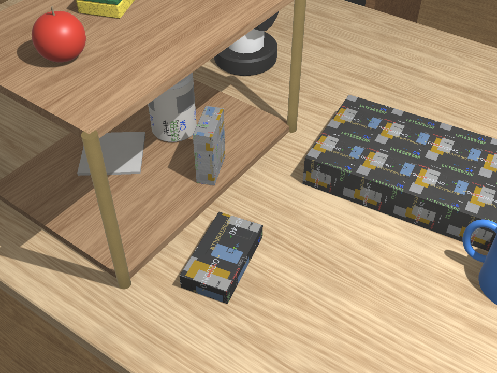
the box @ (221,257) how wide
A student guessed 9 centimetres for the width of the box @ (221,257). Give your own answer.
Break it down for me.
Distance ≈ 80.3 cm
Edge pixels: (199, 244), (245, 268)
Size in the image = √((245 - 199)² + (268 - 244)²) = 52 px
Focal length ≈ 610 px
True size = distance · size in the image / focal length = 80.3 · 52 / 610 = 6.8 cm
